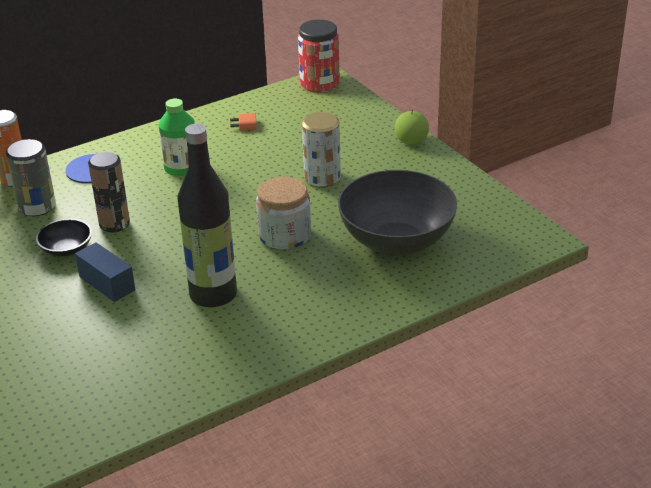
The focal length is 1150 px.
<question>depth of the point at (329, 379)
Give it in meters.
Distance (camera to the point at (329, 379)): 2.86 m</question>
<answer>2.86 m</answer>
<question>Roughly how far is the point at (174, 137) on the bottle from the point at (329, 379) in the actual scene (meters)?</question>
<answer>1.01 m</answer>
